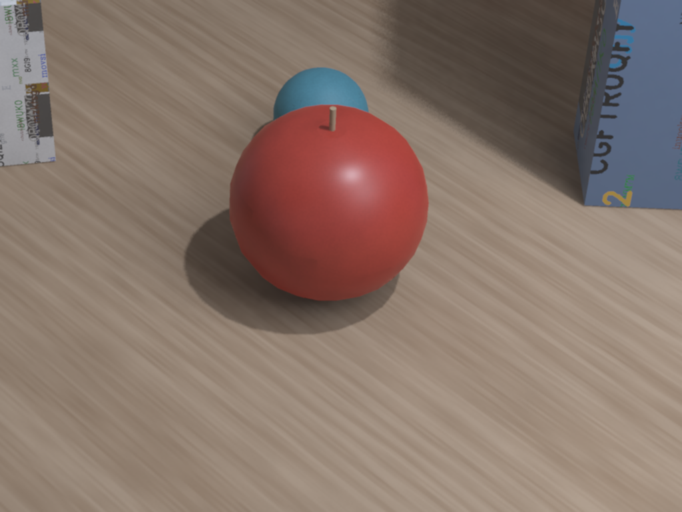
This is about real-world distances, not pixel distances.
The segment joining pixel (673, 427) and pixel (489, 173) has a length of 16.4 cm.
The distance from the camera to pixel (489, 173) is 74.4 cm.
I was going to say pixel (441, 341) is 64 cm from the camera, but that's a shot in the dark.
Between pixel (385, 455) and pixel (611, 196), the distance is 18.1 cm.
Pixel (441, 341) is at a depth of 66.2 cm.
